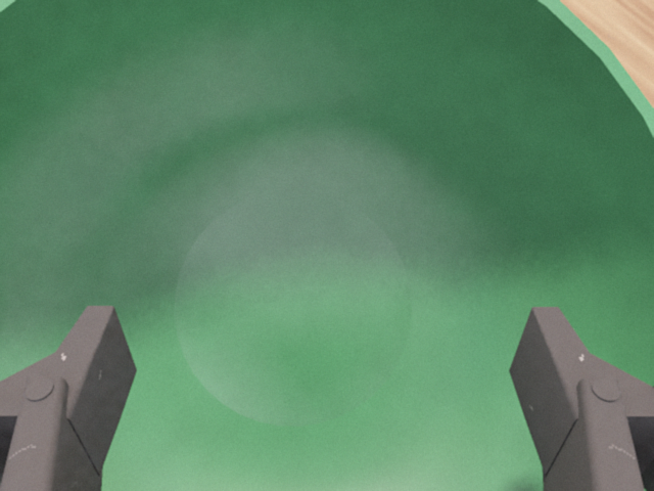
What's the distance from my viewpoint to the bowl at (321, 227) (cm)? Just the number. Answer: 17.3
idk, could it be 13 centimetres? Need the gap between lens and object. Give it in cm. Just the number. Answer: 17.3
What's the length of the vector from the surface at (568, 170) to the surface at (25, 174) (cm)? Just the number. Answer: 14.7
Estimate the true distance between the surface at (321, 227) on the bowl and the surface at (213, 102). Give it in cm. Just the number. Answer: 5.1
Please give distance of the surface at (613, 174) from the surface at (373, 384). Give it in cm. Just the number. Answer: 9.5
